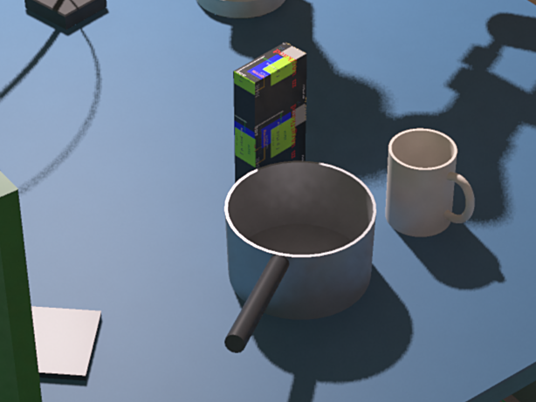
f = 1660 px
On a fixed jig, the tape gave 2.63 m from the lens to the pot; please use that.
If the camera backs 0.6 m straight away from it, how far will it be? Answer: 3.23 m
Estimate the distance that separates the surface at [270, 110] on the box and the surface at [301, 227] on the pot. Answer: 0.2 m
